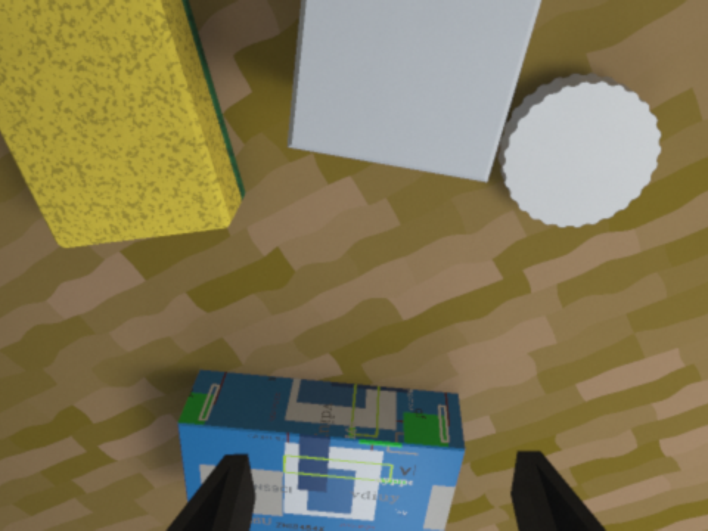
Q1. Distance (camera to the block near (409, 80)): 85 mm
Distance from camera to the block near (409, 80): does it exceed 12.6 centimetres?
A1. no

